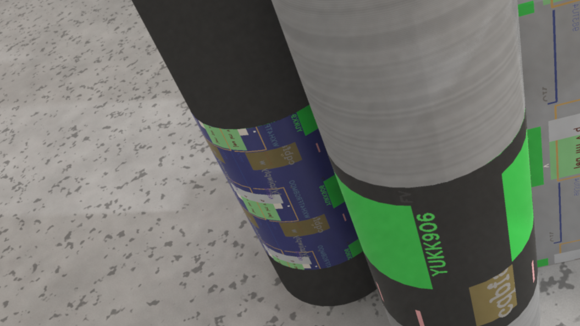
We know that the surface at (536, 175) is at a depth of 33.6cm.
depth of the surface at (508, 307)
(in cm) 31.4
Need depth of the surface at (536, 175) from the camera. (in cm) 33.6
